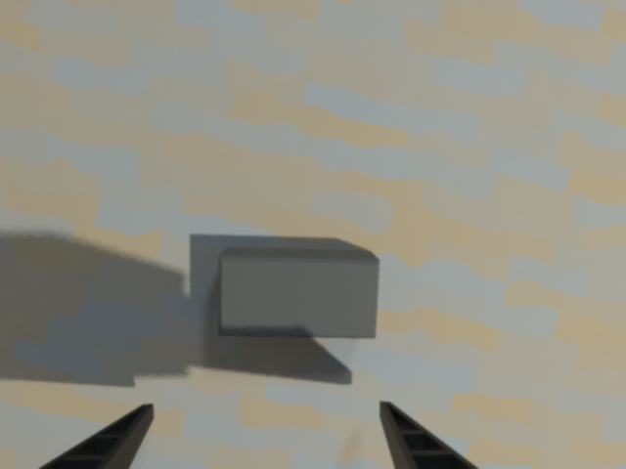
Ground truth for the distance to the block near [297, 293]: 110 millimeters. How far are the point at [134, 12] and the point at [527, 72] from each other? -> 103 millimeters
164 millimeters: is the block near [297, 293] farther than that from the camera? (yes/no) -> No
